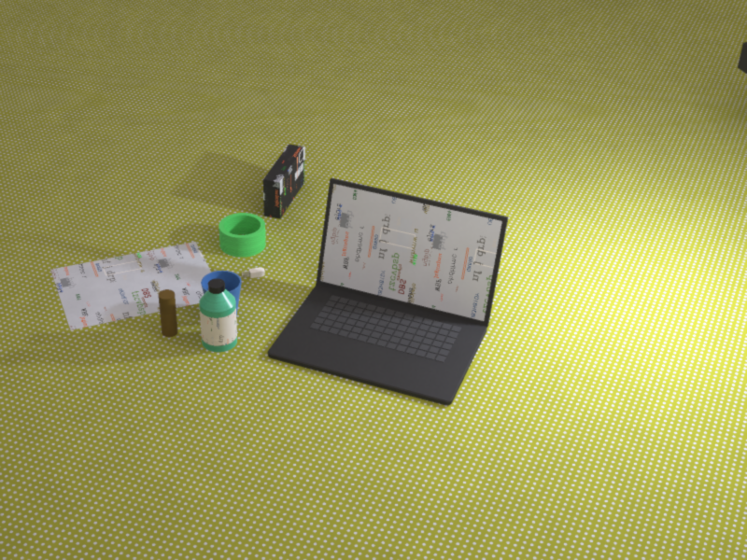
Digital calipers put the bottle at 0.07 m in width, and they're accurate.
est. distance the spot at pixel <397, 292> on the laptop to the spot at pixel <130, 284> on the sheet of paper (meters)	0.58
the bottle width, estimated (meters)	0.07
